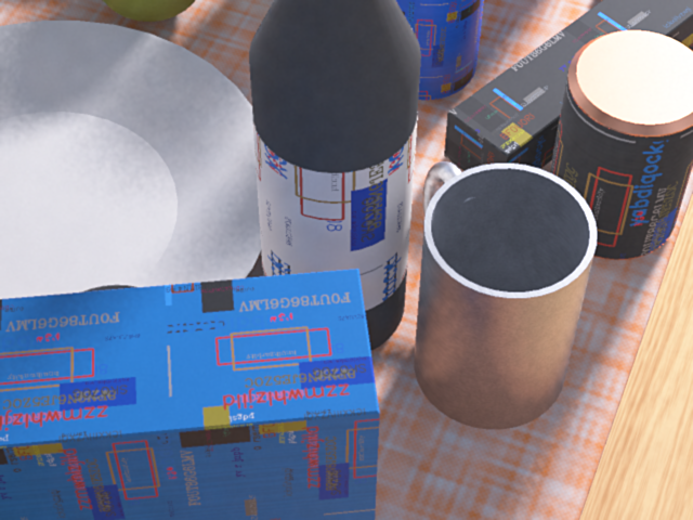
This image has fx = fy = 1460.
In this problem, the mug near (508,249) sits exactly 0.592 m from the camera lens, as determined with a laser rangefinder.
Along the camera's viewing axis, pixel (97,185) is 0.66 m out.
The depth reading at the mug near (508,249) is 0.592 m.
